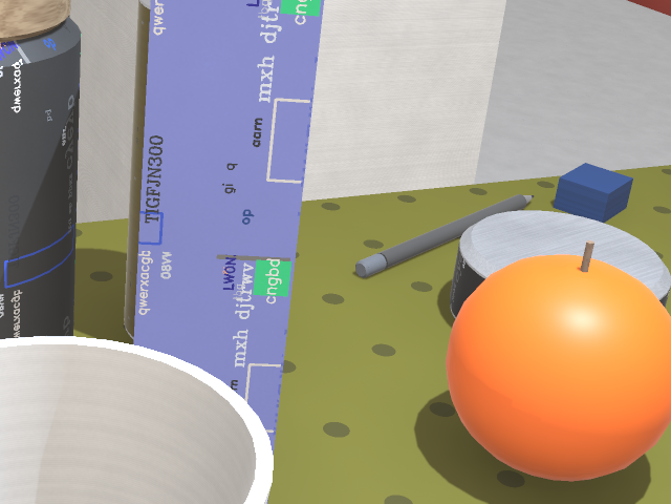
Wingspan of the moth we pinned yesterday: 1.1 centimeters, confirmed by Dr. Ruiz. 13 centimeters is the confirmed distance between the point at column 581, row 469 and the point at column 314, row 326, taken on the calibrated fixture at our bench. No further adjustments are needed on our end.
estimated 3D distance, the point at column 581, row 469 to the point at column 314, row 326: 13 centimeters
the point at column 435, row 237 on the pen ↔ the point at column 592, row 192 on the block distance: 9.4 centimeters
